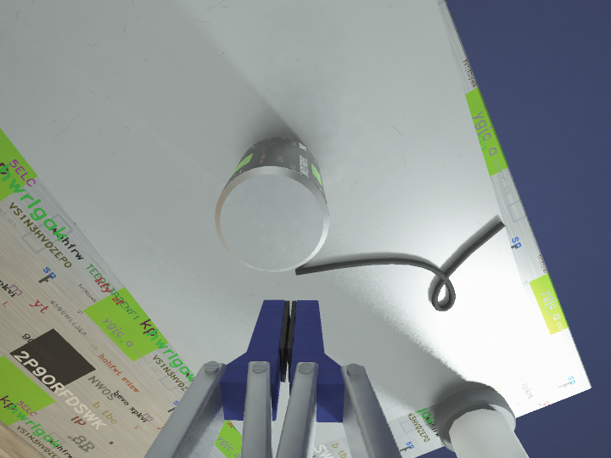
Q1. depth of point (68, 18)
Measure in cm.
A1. Roughly 29.6 centimetres

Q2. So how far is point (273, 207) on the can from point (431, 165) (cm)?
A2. Roughly 17.4 centimetres

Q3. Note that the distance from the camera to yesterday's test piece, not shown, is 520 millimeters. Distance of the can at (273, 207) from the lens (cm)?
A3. Roughly 24.2 centimetres

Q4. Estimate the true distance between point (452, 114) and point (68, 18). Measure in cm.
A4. Roughly 31.5 centimetres

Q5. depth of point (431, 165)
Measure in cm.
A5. Roughly 34.7 centimetres

